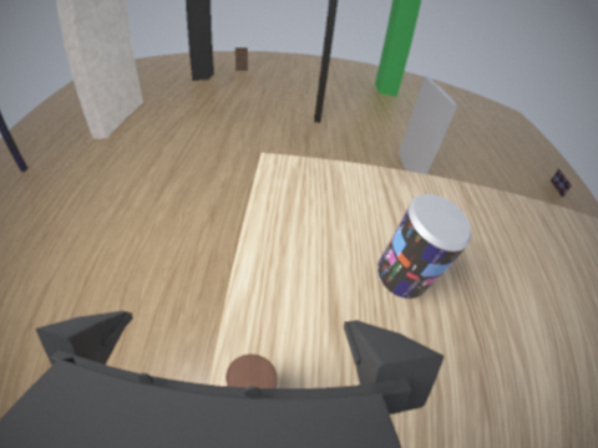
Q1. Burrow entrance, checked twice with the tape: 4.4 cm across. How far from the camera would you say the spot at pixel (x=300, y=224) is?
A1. About 36.3 cm.

